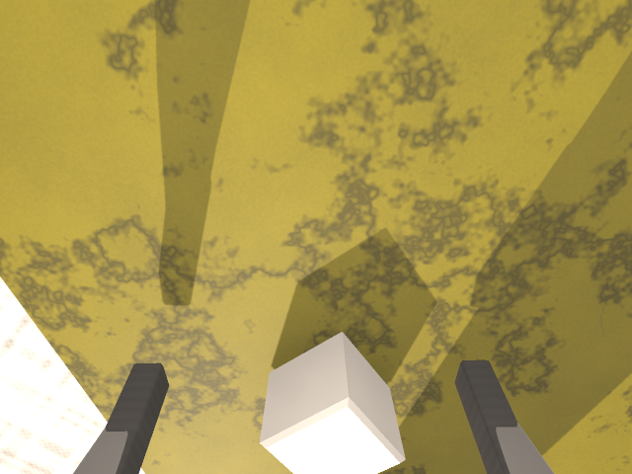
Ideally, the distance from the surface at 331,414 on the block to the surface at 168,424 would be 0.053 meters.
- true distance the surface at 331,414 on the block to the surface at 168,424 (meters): 0.071
